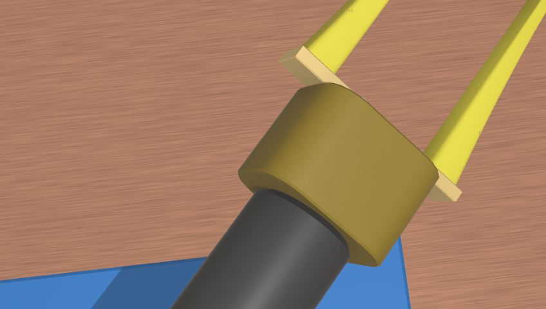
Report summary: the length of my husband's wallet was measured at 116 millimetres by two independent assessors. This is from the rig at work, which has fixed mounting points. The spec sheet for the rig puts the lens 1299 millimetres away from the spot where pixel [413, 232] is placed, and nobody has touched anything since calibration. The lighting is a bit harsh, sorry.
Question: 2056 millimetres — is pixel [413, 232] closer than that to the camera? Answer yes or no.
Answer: yes

